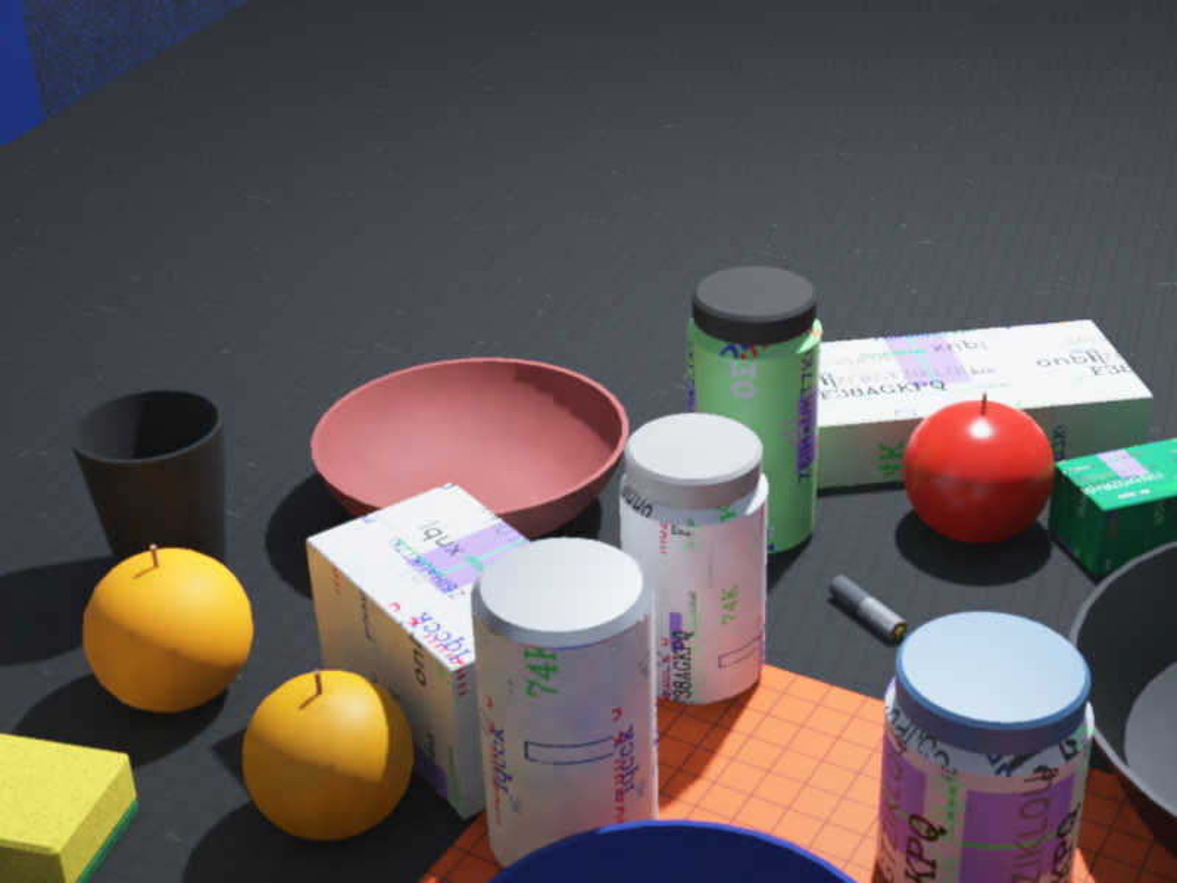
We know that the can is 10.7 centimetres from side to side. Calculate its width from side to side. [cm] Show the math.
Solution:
Actual size = 10.7 cm (given)
Answer: 10.7 cm
